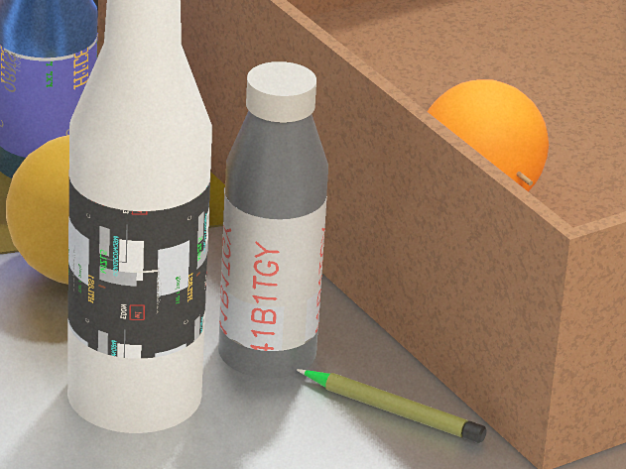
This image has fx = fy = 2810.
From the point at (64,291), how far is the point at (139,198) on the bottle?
16.7 cm

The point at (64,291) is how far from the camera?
132.1 cm

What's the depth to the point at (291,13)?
130.8 cm

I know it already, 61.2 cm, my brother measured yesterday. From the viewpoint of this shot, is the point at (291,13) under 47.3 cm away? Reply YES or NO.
NO

